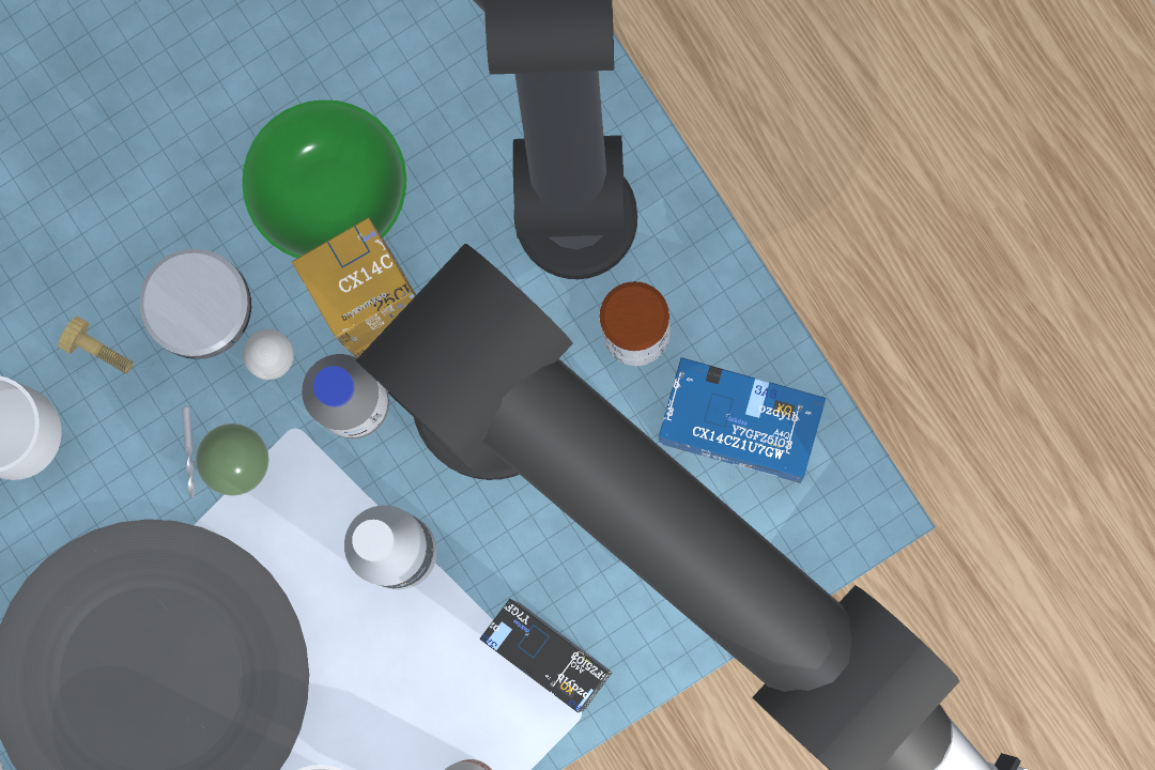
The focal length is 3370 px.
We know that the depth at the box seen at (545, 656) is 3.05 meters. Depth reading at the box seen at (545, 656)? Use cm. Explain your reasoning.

Depth = 305.0 cm (as stated)
Answer: 305.0 cm
